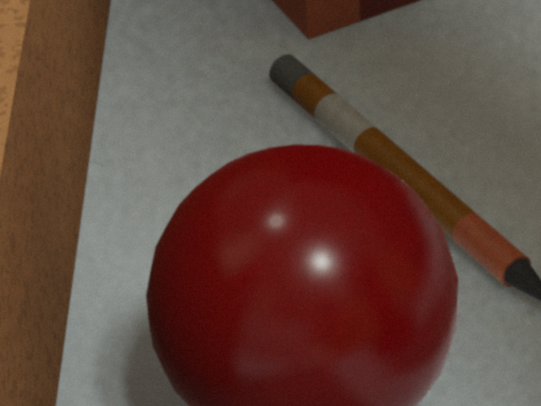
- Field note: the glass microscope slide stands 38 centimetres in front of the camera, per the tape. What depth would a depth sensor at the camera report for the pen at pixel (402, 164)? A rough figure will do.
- The distance from the camera to the pen at pixel (402, 164) is 62 centimetres.
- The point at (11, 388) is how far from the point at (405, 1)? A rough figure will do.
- From the point at (405, 1) to the point at (11, 388) it is 18 centimetres.
